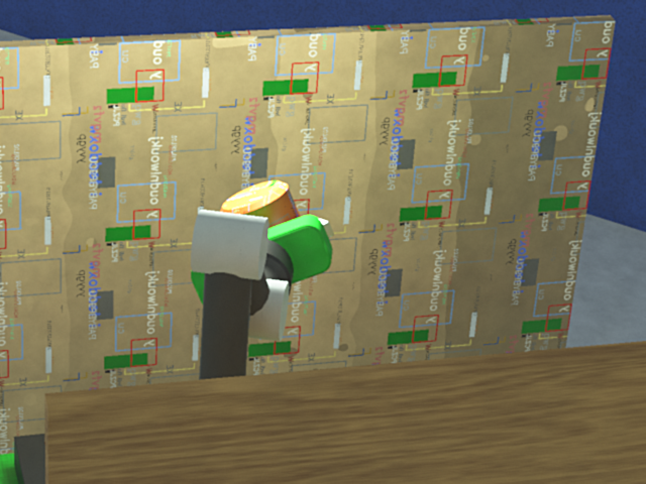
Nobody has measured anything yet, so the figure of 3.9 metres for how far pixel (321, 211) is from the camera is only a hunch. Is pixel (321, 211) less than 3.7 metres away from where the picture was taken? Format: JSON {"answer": true}
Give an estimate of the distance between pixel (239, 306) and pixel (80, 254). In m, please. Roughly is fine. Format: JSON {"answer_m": 0.8}
